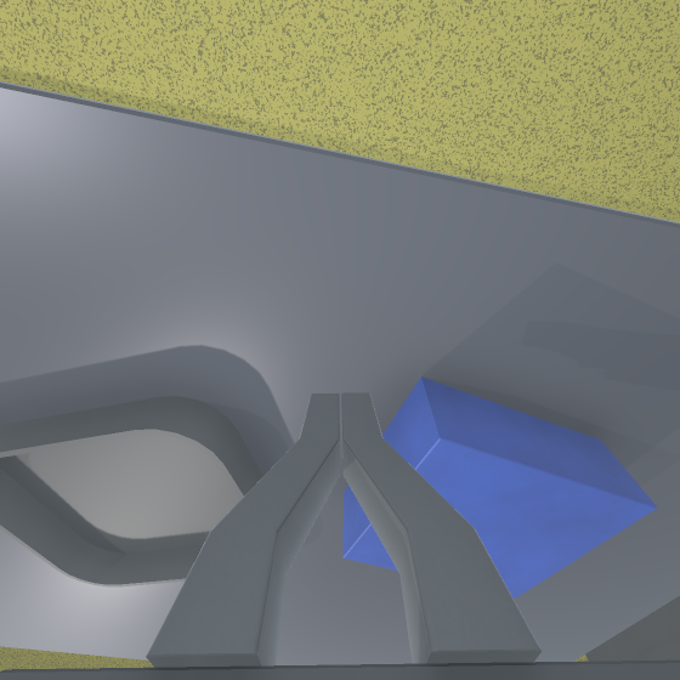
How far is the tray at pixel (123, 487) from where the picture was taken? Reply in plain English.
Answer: Seen from the camera, the tray at pixel (123, 487) lies at a depth of 0.309 m.
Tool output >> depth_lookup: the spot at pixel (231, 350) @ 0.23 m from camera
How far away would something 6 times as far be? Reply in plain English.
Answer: It works out to 1.38 m.
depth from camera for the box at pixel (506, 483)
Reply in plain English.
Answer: The box at pixel (506, 483) has a depth from the camera of 0.207 m.
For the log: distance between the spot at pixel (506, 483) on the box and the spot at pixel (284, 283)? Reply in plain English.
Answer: The vector from the spot at pixel (506, 483) on the box to the spot at pixel (284, 283) has a length of 0.188 m.
